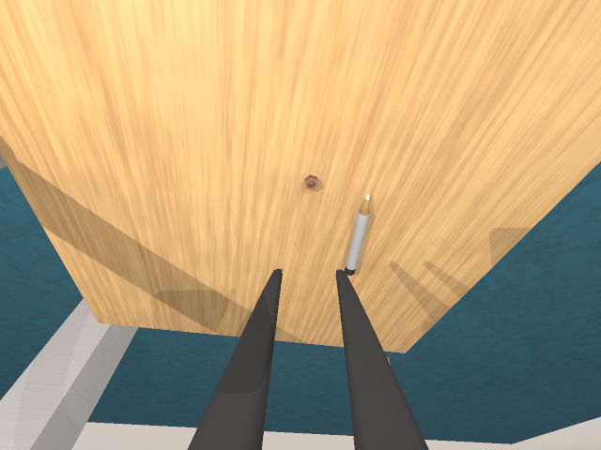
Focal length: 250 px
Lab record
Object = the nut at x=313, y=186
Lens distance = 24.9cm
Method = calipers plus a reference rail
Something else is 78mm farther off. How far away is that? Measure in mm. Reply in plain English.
That would be 327mm.
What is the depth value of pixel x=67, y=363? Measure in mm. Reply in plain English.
It's 1184mm away.
